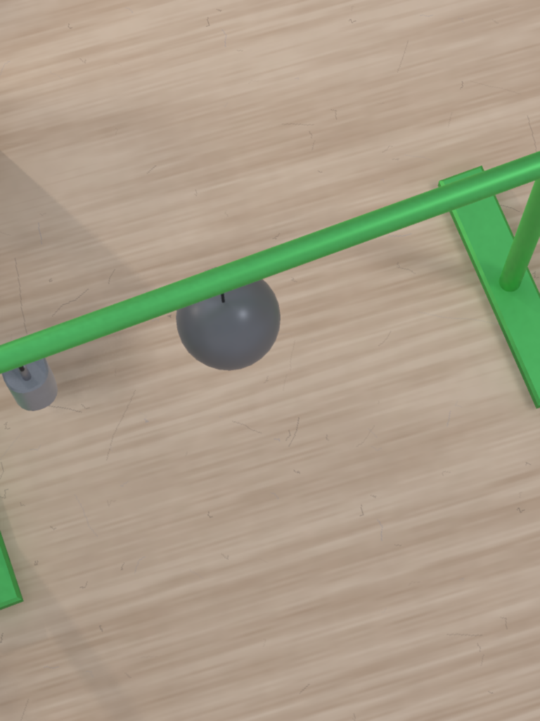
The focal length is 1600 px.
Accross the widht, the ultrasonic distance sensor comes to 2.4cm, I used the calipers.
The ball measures 5.4cm across.
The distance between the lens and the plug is 83.6cm.
